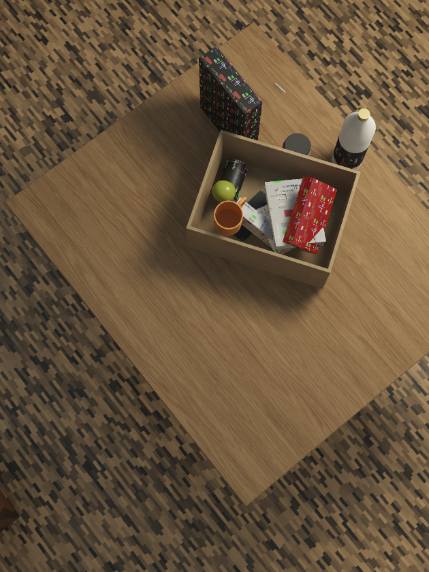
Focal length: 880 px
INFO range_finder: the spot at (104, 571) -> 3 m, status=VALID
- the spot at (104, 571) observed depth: 3 m
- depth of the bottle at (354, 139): 2.3 m
